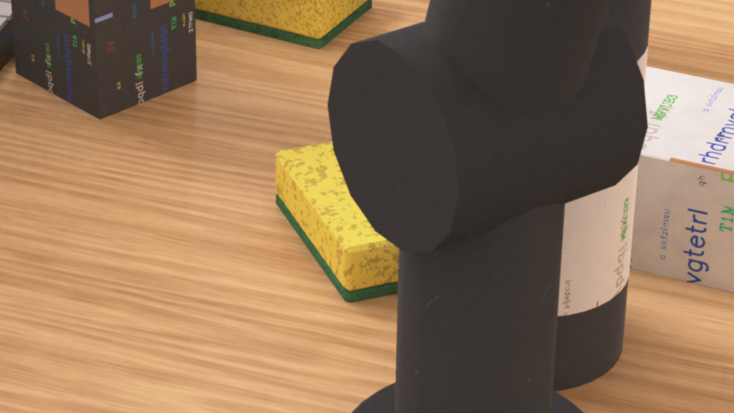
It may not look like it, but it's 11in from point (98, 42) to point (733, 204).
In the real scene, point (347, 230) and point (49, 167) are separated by 6in, point to point.
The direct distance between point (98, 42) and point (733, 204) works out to 11in.
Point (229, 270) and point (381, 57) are 9in apart.
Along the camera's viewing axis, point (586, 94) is 27in out.
